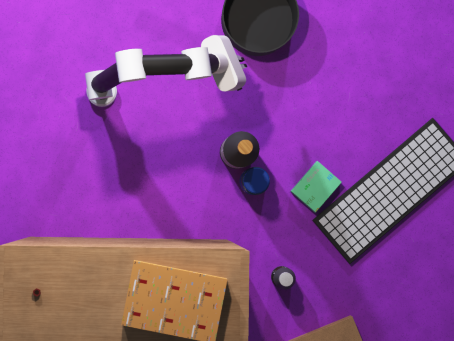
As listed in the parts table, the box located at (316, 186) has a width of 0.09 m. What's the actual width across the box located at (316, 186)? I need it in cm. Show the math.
Physical size = 9.0 cm (your figure)
Answer: 9.0 cm
